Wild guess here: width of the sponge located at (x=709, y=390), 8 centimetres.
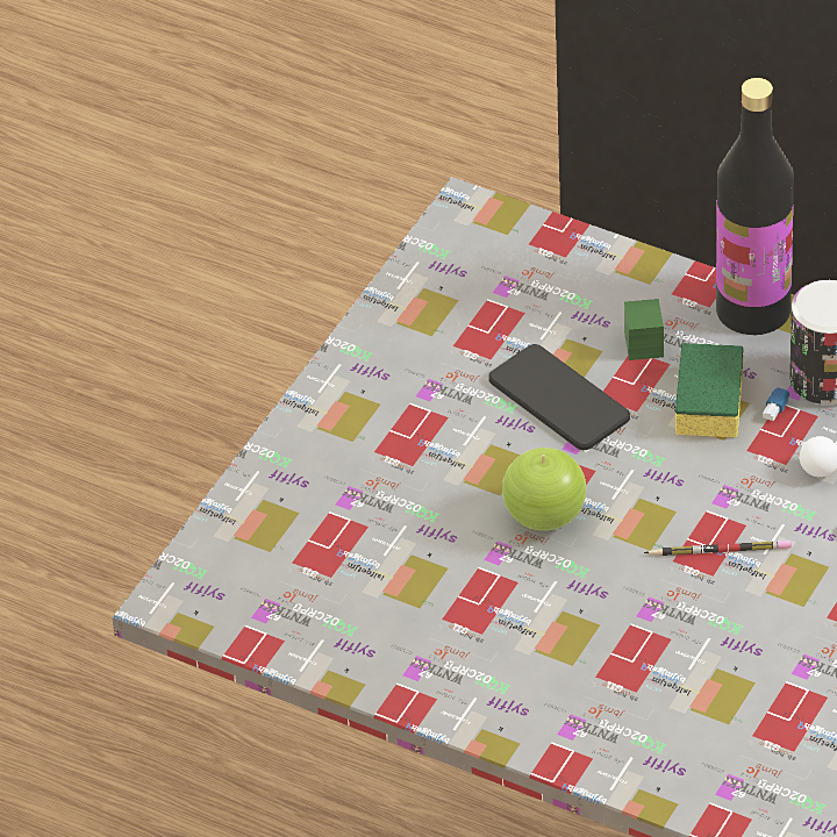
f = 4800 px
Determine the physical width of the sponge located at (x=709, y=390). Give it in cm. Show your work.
Depth ≈ 474.4 cm
Edges: (677, 388), (740, 391)
Size in the image = √((740 − 677)² + (391 − 388)²) = 63 px
Actual size = depth × size in the image ÷ focal length = 474.4 × 63 ÷ 4800 = 6.2 cm
